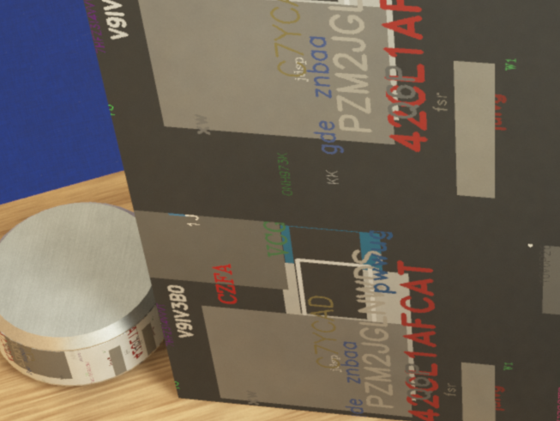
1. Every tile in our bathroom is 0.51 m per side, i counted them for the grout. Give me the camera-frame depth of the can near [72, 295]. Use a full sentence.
Seen from the camera, the can near [72, 295] lies at a depth of 0.782 m.
